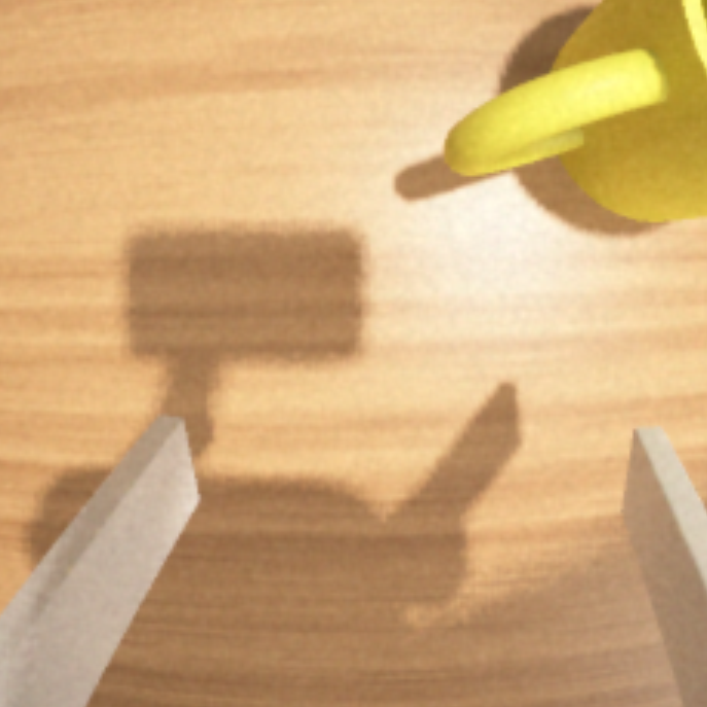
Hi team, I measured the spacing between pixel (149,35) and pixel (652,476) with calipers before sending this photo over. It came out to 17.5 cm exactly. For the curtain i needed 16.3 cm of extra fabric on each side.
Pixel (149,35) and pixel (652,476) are 17.5 cm apart.
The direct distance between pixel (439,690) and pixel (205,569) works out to 8.5 cm.
